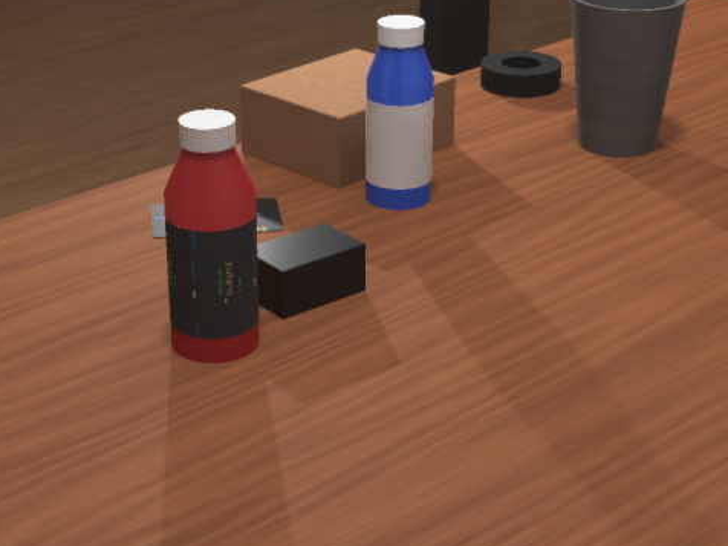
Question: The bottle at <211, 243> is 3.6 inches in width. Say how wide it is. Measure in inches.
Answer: 3.6

